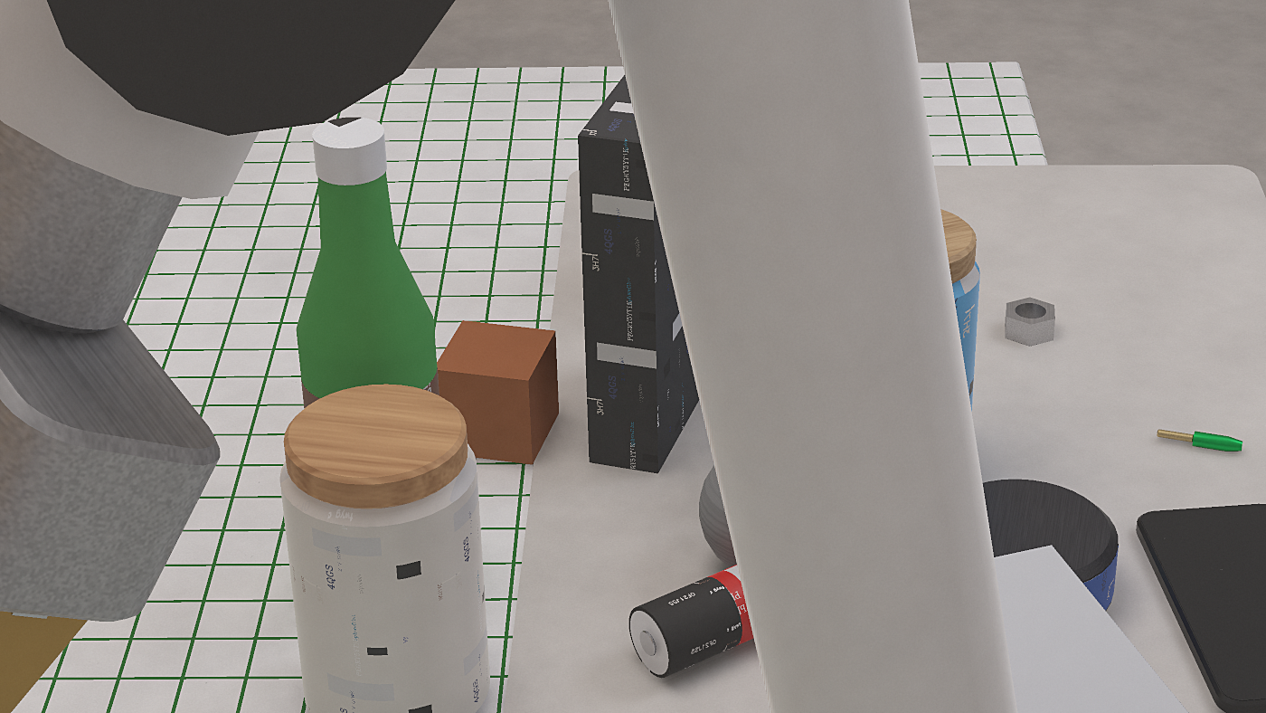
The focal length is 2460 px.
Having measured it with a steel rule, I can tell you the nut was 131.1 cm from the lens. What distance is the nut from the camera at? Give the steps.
Distance = 131.1 cm (from the question)
So the depth is 131.1 cm.
